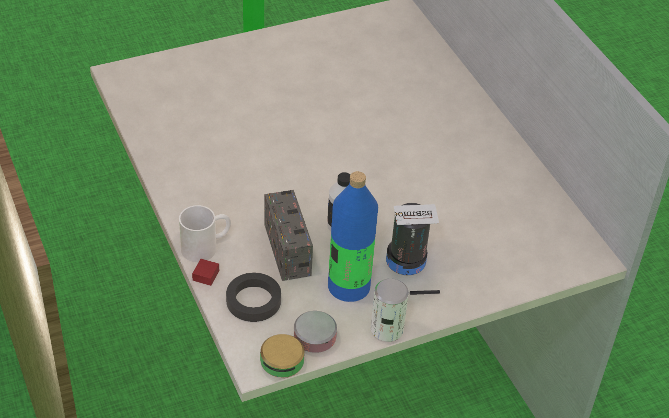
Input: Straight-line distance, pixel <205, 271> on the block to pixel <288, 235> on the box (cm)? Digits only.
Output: 19
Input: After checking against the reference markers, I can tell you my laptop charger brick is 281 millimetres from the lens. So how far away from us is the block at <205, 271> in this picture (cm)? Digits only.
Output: 251
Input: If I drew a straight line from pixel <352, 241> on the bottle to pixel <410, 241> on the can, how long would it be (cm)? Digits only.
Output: 16
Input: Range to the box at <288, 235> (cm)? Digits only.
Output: 249
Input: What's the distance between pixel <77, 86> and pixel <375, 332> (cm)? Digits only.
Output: 201
